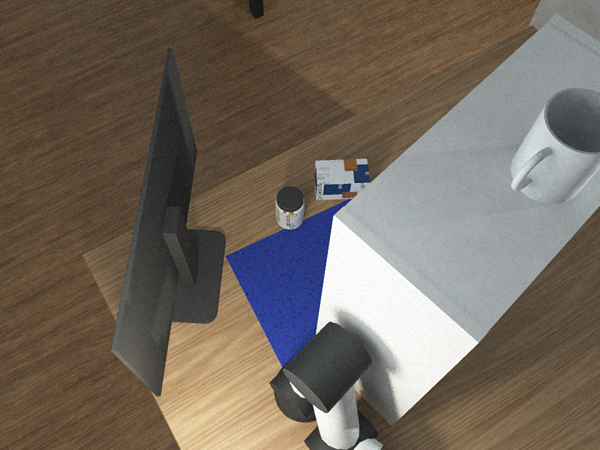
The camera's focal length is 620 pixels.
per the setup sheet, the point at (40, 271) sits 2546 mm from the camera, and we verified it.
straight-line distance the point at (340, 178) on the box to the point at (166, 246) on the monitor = 480 mm.
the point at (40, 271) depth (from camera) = 2546 mm.
